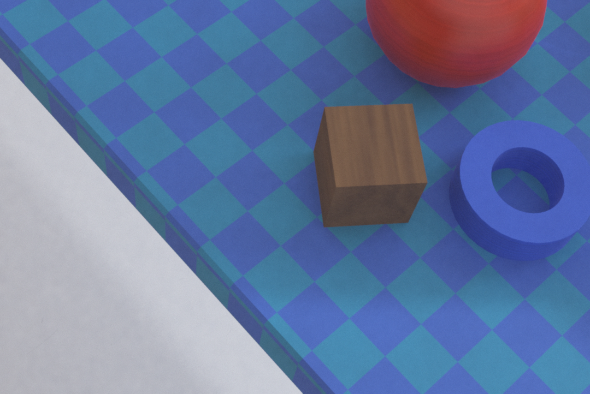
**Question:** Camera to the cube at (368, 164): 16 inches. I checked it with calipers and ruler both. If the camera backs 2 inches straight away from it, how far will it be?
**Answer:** Going by the figure you gave, it's 18 inches.

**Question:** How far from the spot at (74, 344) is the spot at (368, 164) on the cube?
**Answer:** 34.9 inches

